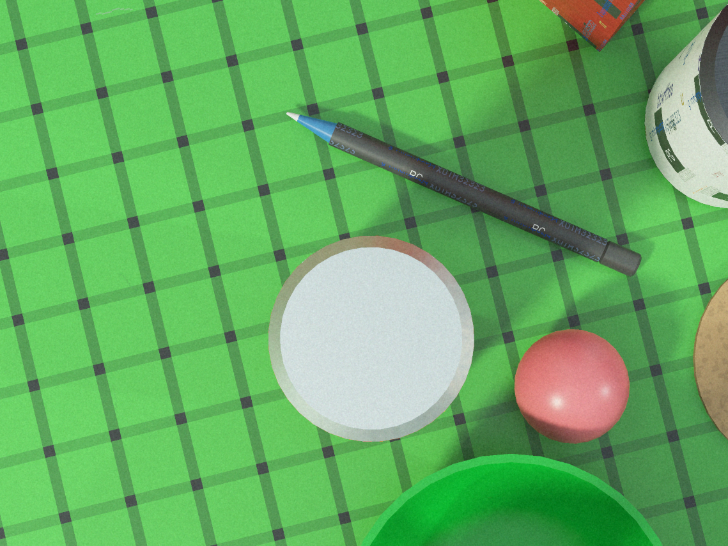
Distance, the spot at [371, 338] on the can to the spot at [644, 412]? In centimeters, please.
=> 16.4 centimeters
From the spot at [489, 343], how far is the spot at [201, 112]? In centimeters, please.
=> 14.4 centimeters
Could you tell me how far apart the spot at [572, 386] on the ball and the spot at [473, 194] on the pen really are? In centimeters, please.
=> 8.7 centimeters
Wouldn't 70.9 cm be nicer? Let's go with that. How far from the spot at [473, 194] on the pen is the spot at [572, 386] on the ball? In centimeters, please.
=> 8.7 centimeters
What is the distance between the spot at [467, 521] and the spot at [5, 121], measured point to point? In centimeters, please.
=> 23.7 centimeters
